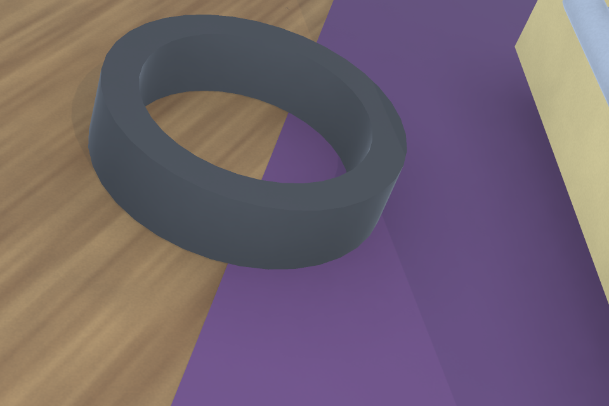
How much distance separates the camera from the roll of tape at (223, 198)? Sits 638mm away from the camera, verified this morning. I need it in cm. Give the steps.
Depth ≈ 63.8 cm, as given
There's nothing to calculate: the depth is 63.8 cm.
